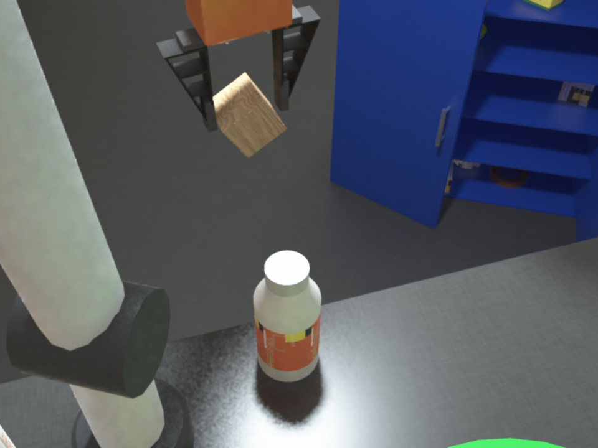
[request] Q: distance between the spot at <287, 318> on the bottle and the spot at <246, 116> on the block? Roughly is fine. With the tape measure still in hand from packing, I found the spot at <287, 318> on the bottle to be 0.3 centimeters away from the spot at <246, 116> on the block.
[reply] Roughly 20 centimeters. The 0.3 centimeters figure must have the wrong number or unit.
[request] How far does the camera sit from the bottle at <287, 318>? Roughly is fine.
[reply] About 43 centimeters
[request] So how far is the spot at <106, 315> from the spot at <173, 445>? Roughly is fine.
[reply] About 14 centimeters
